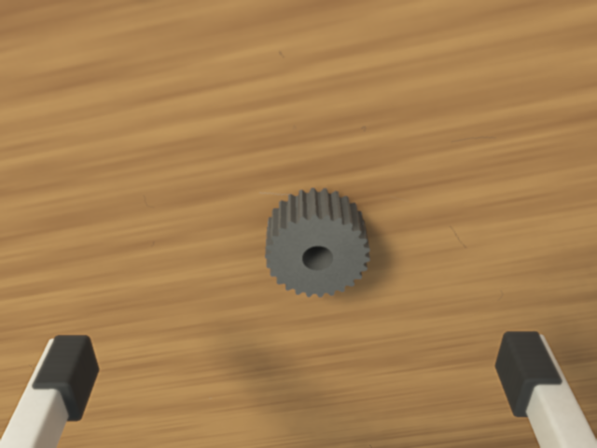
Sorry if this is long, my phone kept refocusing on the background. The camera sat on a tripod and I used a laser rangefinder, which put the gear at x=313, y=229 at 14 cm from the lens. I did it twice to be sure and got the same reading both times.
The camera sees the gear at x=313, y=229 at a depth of 14 cm.
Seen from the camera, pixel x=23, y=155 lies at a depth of 14 cm.
